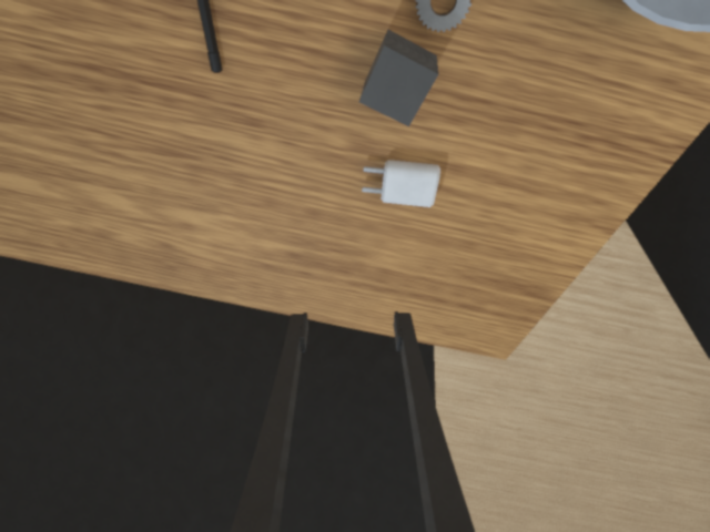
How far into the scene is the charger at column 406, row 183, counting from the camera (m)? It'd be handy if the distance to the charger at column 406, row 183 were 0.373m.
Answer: about 0.309m
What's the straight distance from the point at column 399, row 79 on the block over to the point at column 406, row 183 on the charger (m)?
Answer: about 0.087m
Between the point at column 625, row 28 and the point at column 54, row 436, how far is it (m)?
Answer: about 0.822m
